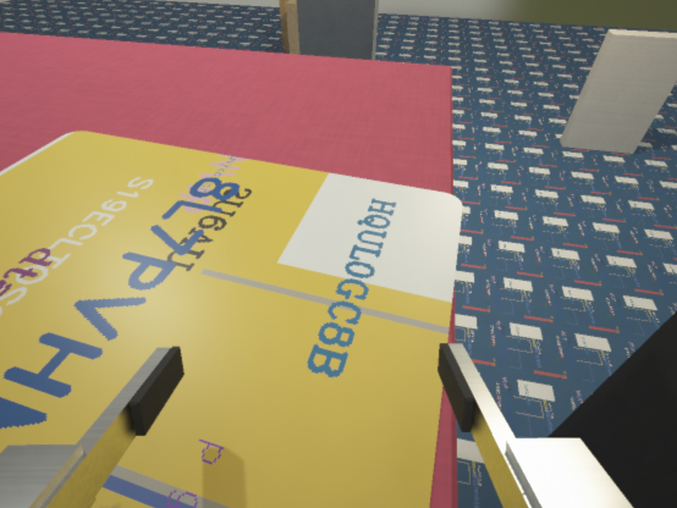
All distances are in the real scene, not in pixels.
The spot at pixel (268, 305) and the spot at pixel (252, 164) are 10.8 cm apart.
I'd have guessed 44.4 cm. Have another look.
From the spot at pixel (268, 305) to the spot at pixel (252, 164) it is 10.8 cm.
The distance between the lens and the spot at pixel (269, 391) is 12.8 cm.
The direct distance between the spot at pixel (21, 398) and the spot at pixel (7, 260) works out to 7.6 cm.
